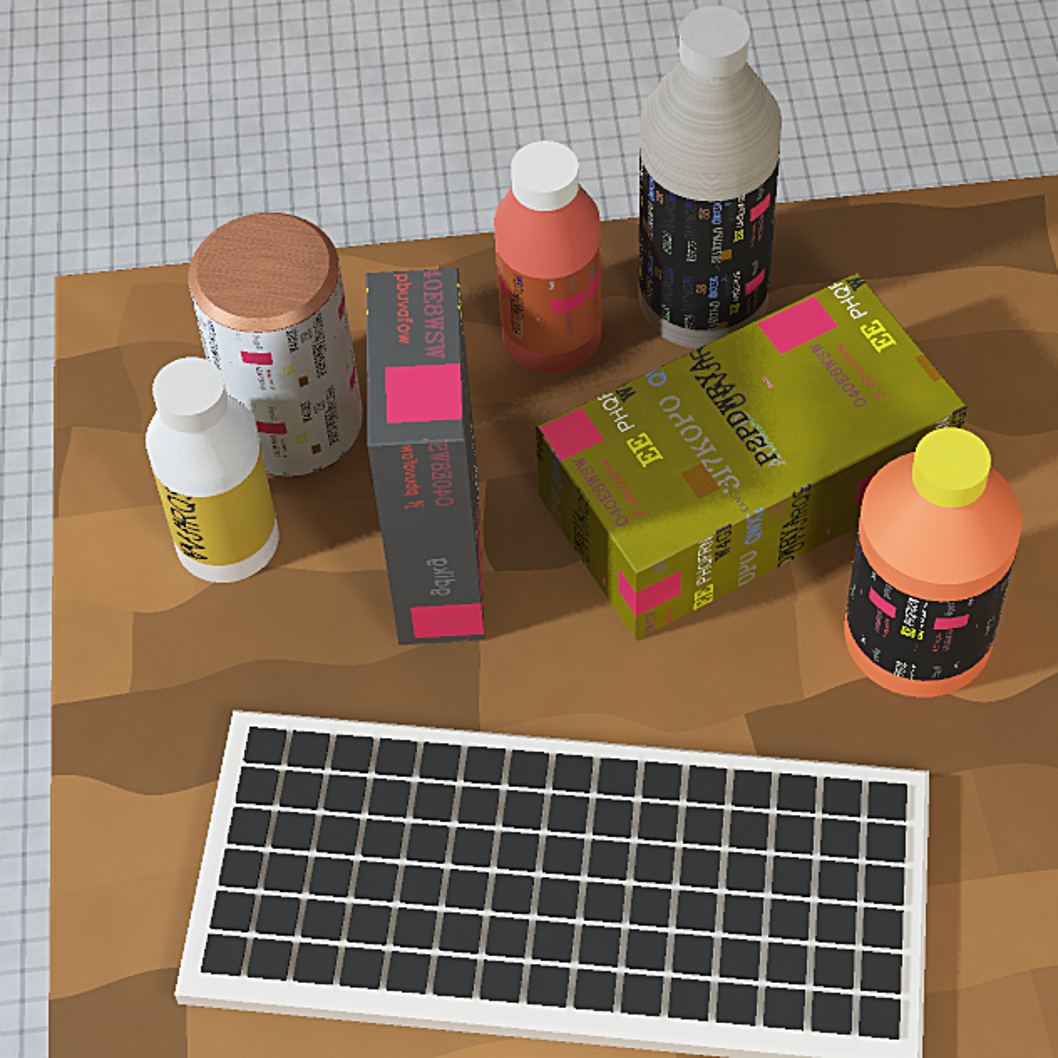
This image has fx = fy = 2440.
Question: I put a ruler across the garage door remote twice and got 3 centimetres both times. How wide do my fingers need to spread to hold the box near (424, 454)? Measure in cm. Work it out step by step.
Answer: Depth ≈ 96.9 cm
Opposite edges: (371, 461), (474, 452)
Apparent size = √((474 - 371)² + (461 - 452)²) = 103 px
Actual size = depth · apparent size / focal length = 96.9 · 103 / 2440 = 4.1 cm
